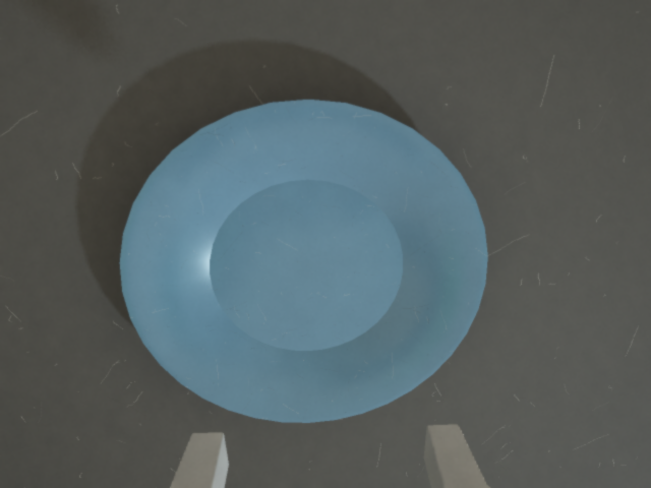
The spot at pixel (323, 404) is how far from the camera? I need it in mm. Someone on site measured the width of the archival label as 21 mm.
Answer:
249 millimeters
